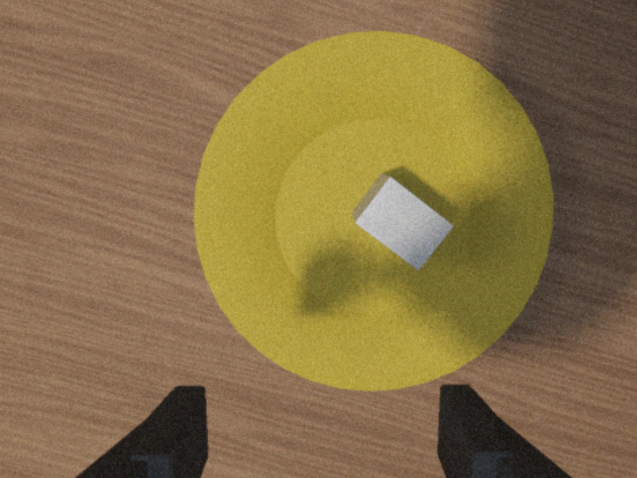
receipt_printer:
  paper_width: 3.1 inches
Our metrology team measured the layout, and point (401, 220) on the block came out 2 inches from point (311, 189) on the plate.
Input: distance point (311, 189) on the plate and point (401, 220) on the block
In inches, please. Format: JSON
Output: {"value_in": 2}
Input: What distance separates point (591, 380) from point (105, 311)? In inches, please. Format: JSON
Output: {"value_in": 9.1}
